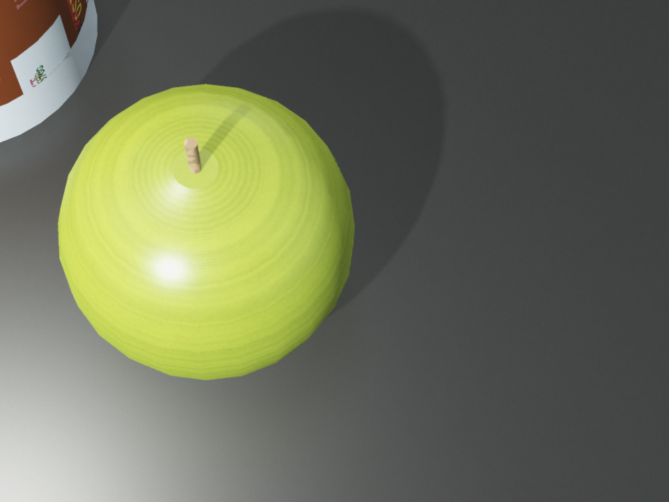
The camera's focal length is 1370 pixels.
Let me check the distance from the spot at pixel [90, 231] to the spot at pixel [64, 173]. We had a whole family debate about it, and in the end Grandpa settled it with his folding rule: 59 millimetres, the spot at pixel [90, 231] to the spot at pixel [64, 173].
Straight line: 59 millimetres.

